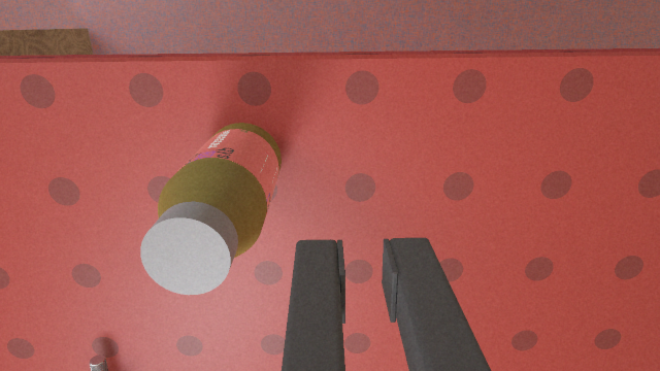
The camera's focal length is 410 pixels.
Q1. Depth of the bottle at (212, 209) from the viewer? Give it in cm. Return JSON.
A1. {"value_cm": 14.5}

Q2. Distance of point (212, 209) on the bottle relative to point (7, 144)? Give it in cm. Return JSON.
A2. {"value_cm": 17.1}

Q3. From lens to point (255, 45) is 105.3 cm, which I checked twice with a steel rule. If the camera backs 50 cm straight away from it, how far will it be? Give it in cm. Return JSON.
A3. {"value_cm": 155.3}

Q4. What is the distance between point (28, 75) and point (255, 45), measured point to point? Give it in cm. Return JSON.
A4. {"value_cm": 86.1}

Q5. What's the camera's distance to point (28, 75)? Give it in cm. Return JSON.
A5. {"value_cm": 24.3}

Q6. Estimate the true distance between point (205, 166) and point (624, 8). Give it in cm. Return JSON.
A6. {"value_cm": 123.8}

